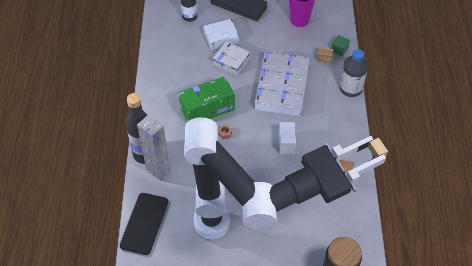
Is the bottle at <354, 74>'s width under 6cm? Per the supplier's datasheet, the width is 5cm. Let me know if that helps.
Yes.
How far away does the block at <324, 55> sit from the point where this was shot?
Approximately 155cm.
